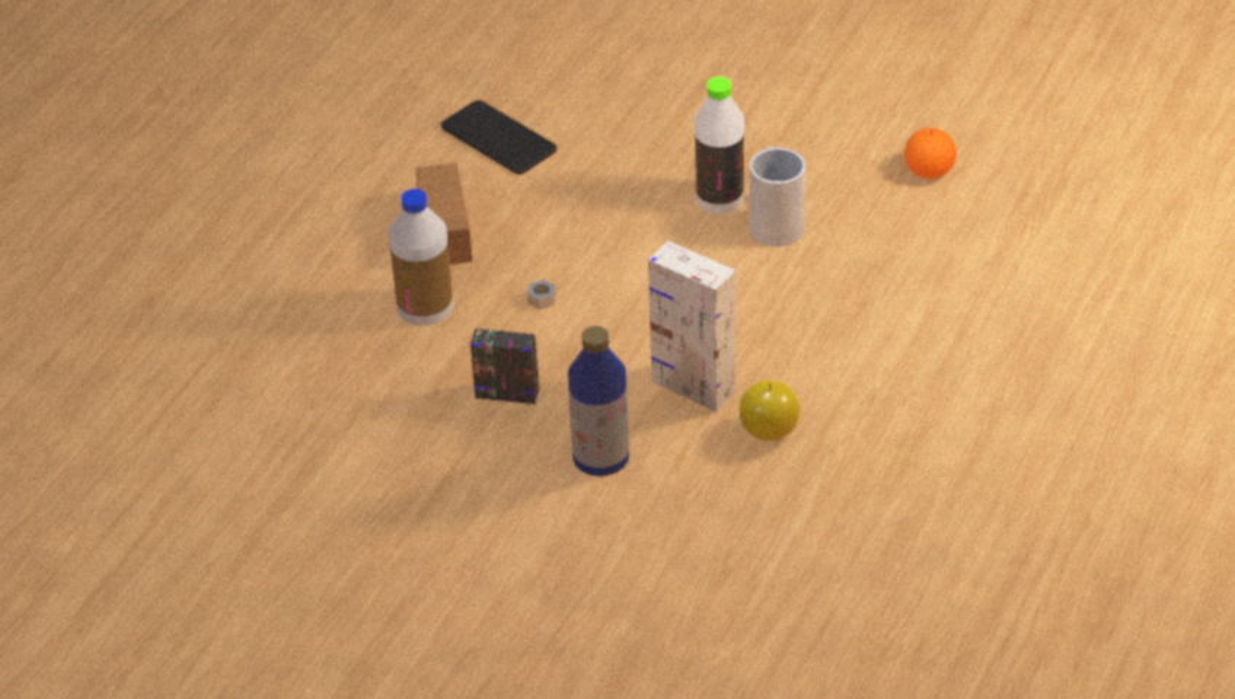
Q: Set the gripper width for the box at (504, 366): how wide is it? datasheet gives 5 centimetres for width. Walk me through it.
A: Actual span = 5.0 cm (from the question)
So the width is 5.0 cm.
